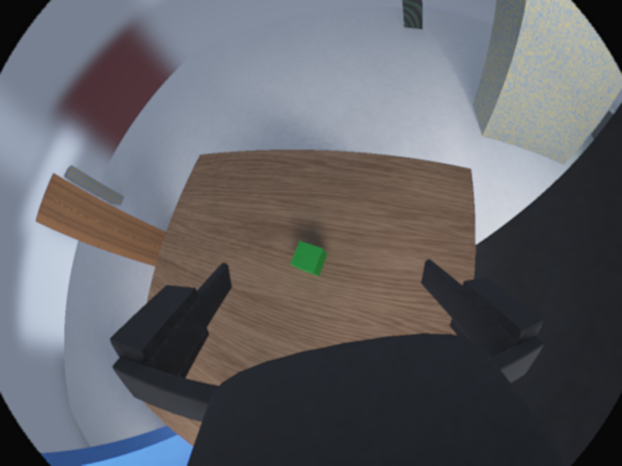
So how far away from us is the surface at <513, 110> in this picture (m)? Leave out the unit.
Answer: 0.704
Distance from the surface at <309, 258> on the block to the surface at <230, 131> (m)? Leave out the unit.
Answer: 1.696
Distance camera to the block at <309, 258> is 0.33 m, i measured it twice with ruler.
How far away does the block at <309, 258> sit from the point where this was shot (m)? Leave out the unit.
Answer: 0.33
